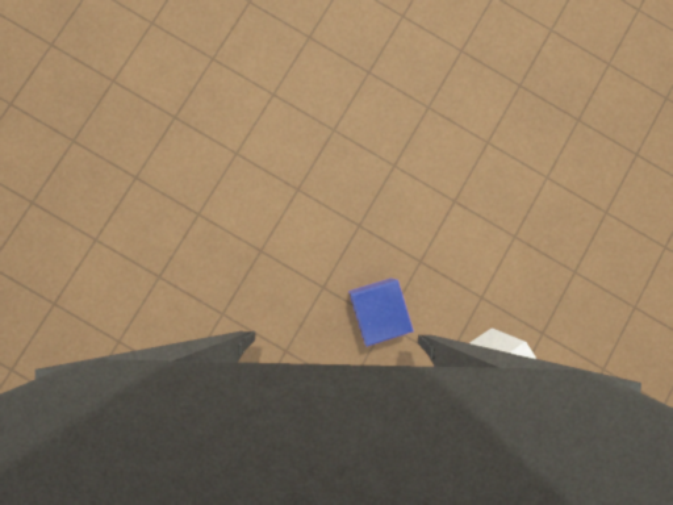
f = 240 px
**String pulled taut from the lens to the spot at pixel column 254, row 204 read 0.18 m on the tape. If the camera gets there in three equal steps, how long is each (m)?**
It works out to 0.06 m.

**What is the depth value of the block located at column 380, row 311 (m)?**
0.158 m from the camera.

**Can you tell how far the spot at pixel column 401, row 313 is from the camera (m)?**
The depth is 0.158 m.

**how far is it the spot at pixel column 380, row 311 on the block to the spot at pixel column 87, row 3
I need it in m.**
It comes to 0.322 m.

